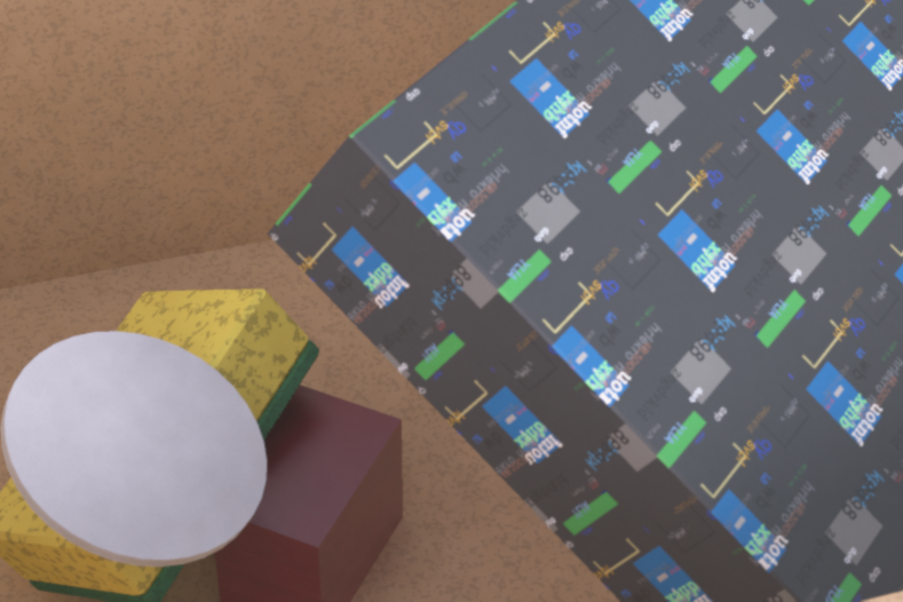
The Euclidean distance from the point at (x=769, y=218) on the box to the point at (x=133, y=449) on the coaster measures 217 millimetres.
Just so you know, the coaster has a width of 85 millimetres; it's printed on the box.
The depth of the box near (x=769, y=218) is 582 millimetres.
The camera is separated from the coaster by 634 millimetres.
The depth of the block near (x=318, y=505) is 680 millimetres.
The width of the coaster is 85 millimetres.
